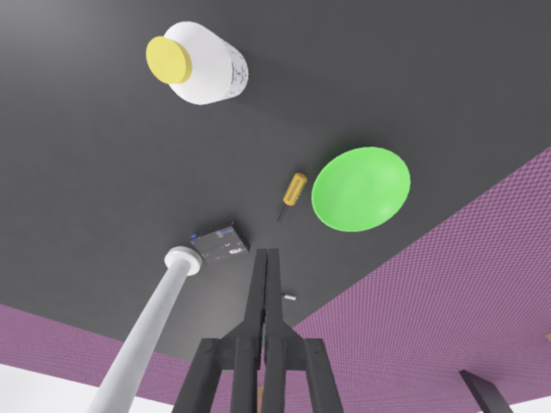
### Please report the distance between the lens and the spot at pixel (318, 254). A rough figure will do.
51 cm

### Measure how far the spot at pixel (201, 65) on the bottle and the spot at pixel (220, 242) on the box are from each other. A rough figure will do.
36 cm

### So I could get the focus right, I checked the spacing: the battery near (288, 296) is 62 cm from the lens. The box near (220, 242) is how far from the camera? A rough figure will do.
49 cm

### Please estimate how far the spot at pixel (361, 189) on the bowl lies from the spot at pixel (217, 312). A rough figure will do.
62 cm

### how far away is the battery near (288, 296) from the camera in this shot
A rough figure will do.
62 cm

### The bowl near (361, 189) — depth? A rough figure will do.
43 cm

